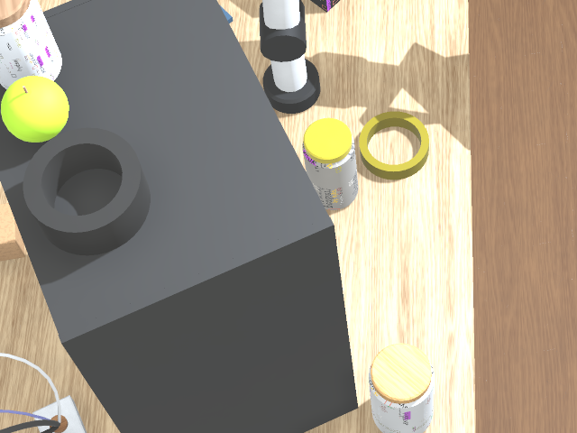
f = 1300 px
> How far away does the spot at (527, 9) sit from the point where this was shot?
2.74 m
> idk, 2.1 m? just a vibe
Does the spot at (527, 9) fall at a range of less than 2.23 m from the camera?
no
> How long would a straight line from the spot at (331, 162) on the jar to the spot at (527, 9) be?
1.21 m
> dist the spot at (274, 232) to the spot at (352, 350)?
0.53 m
